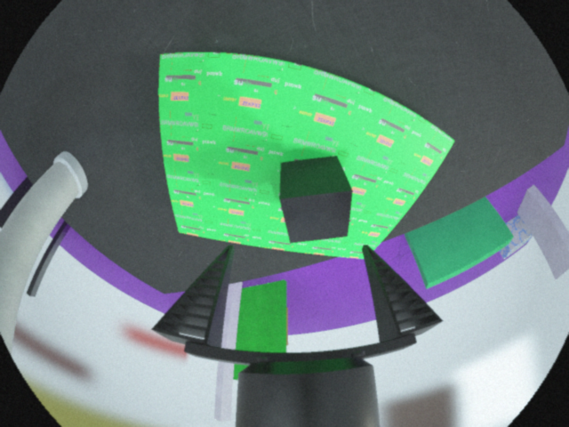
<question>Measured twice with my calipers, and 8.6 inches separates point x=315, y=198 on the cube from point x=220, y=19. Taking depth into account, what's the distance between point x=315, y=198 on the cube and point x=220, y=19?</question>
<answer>I get 8.6 inches.</answer>
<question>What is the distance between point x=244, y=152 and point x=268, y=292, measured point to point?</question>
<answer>Straight line: 90.8 inches.</answer>
